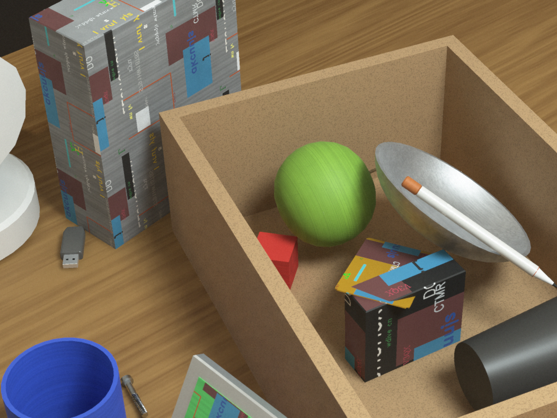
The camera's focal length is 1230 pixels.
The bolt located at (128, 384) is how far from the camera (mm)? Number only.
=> 888
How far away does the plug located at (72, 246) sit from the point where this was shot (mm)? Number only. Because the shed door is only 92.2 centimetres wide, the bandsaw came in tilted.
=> 1006
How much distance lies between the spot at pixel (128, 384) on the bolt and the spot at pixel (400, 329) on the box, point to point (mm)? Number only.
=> 200
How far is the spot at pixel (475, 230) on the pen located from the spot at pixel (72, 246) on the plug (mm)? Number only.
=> 338
